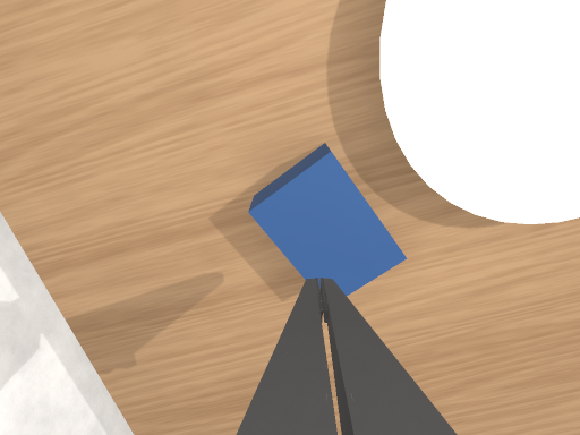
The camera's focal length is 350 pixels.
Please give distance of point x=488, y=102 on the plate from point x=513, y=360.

17.8 cm

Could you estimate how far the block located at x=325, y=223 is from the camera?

17.3 cm

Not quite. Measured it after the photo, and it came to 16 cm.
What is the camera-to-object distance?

16 cm

